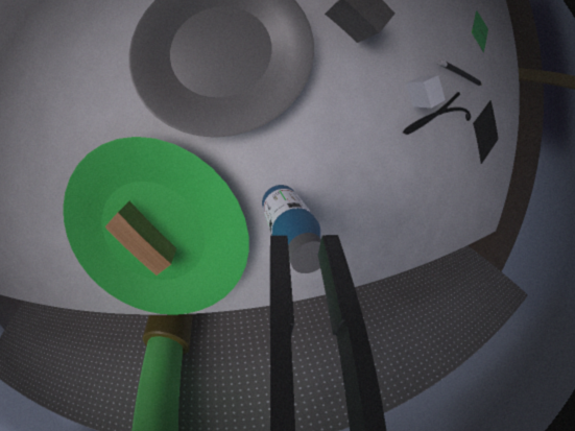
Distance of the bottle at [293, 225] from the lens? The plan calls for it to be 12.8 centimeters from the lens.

17.8 centimeters

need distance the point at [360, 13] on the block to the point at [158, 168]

26.5 centimeters

